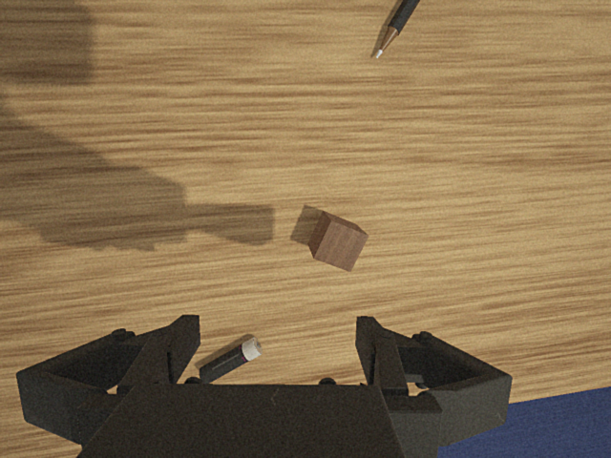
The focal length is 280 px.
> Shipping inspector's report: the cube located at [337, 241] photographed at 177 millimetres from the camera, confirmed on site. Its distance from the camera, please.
177 millimetres
